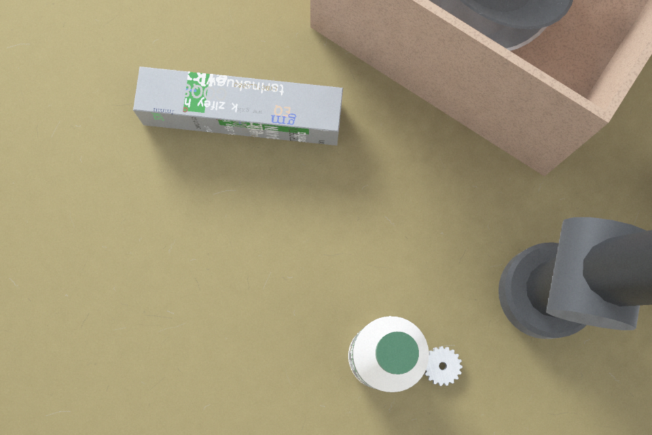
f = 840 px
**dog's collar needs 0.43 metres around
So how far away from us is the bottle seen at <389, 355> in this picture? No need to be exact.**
Approximately 0.59 metres.

